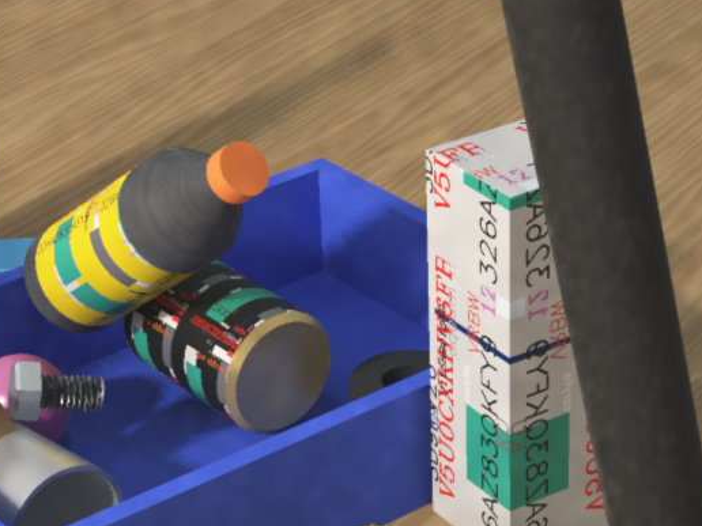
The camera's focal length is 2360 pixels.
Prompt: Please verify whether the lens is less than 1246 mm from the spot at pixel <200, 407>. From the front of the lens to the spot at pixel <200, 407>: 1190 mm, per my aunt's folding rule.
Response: yes

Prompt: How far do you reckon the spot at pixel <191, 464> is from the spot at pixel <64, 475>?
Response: 78 mm

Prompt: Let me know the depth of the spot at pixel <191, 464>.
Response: 1143 mm

